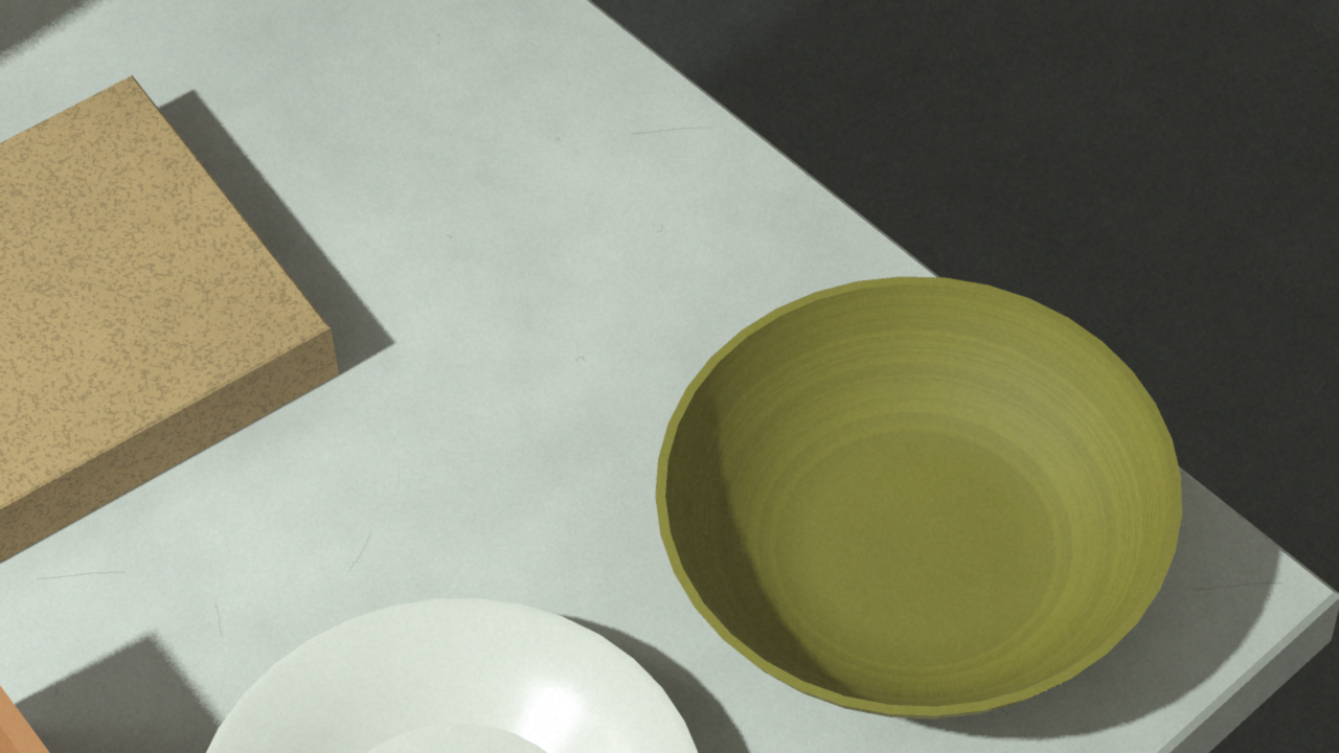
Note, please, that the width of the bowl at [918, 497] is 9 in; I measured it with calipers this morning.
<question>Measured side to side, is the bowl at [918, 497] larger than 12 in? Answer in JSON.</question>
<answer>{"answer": false}</answer>
